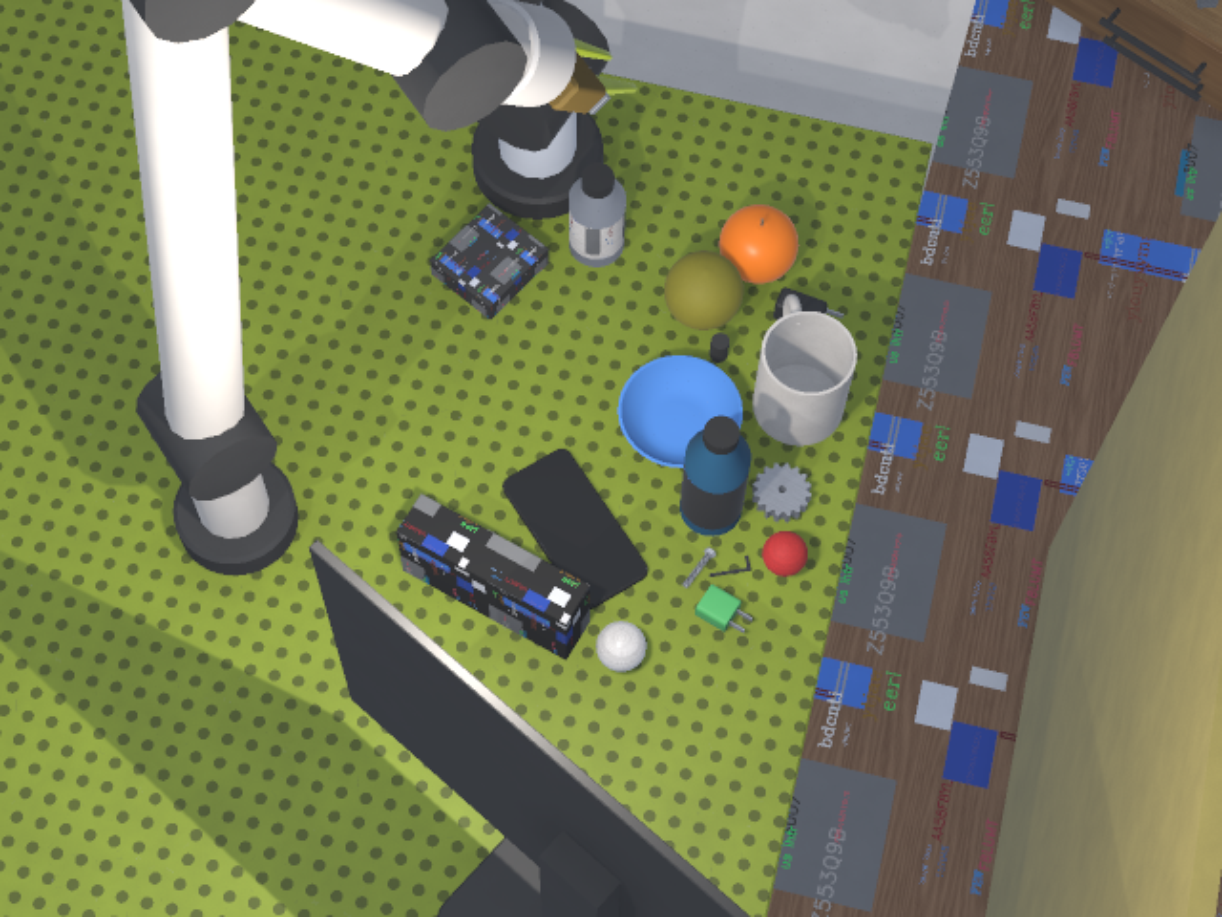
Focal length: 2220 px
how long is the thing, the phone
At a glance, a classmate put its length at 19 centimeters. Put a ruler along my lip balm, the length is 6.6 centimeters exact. 14 centimeters
